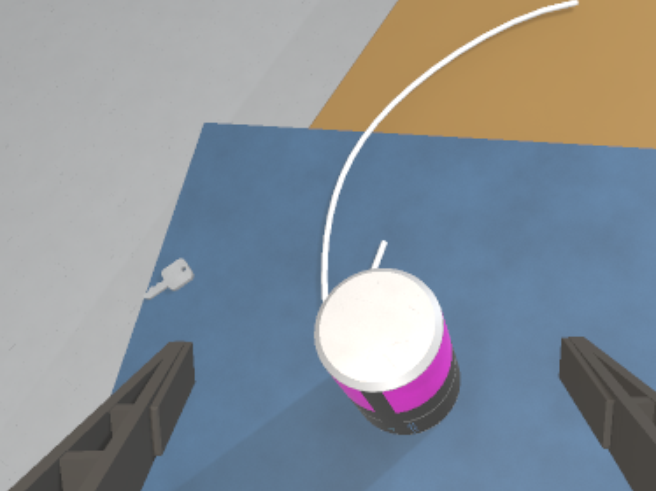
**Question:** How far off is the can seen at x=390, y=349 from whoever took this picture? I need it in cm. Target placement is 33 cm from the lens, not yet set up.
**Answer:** 42.6 cm.

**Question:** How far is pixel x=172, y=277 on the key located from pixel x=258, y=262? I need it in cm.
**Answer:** 6.8 cm.

